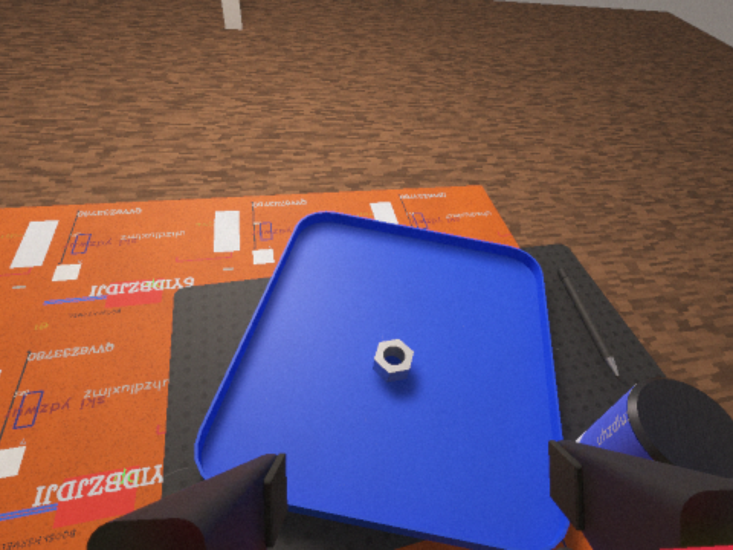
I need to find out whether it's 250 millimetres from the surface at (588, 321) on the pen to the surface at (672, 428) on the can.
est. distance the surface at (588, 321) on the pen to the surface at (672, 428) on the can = 195 millimetres
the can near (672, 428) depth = 264 millimetres
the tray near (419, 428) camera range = 365 millimetres
